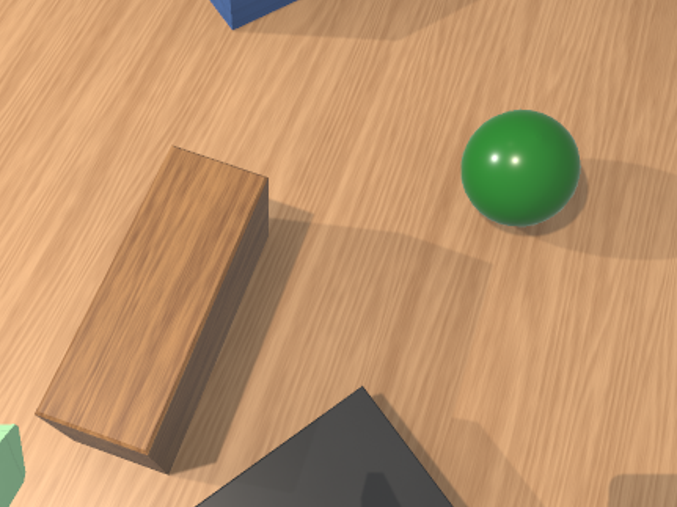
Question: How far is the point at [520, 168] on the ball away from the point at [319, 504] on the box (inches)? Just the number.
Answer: 7

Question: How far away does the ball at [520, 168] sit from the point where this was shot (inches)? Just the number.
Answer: 13

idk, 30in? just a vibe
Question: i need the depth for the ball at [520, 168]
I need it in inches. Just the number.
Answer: 13

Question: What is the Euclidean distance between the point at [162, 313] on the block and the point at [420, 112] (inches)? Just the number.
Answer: 8

